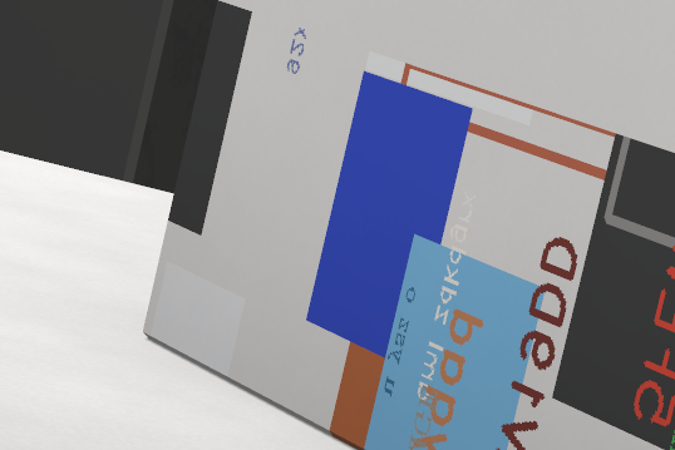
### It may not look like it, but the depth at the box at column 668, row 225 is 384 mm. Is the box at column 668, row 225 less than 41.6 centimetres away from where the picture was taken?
Yes

